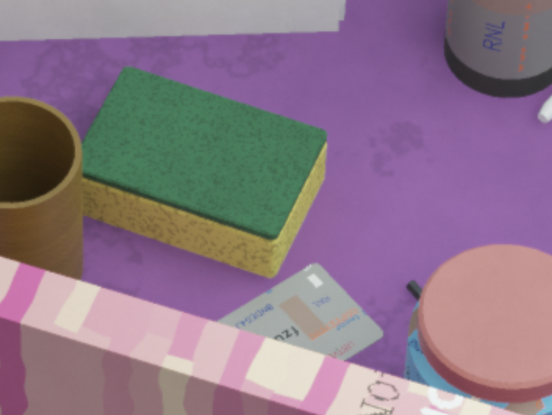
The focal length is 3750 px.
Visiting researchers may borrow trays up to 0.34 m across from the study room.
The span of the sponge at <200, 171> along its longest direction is 0.11 m.
